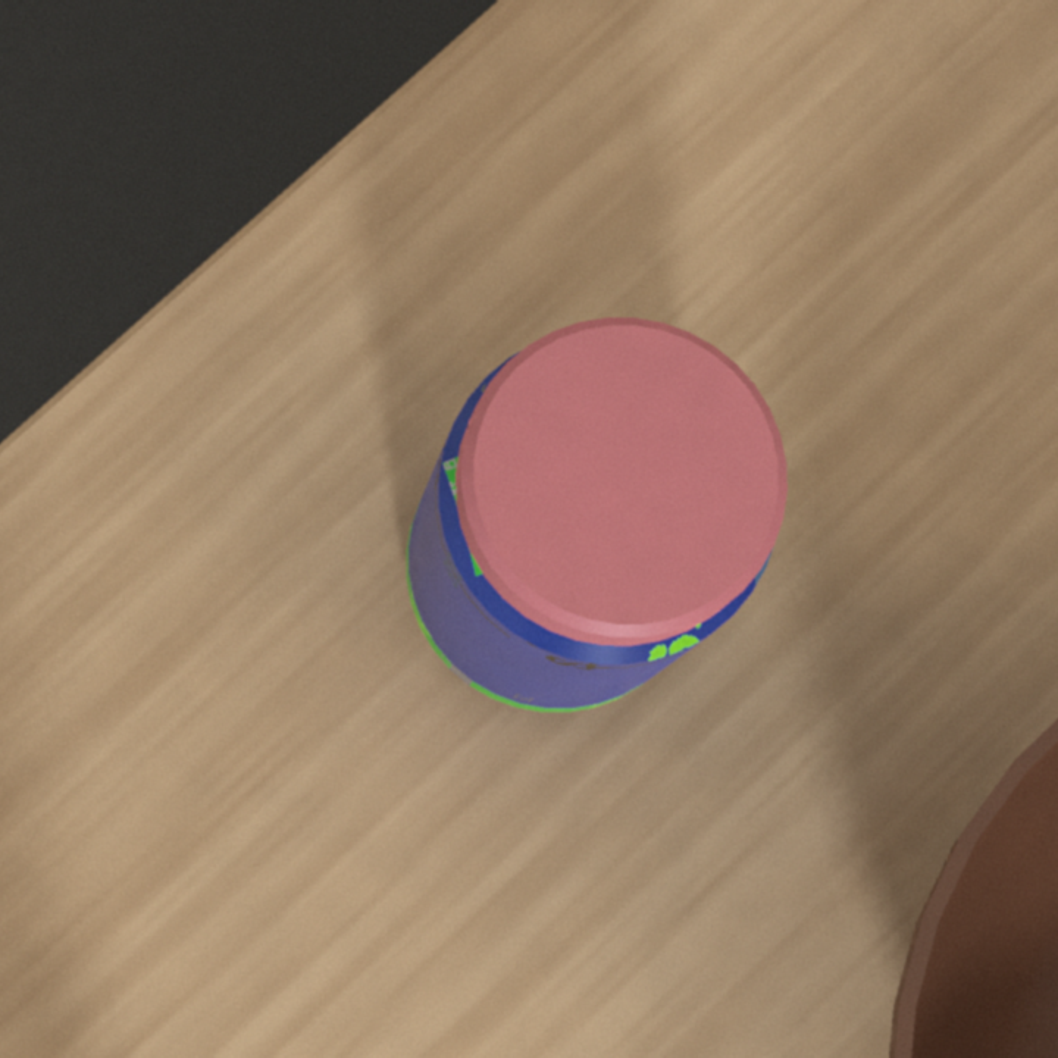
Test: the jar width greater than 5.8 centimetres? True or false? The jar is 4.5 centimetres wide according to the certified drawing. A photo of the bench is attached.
false
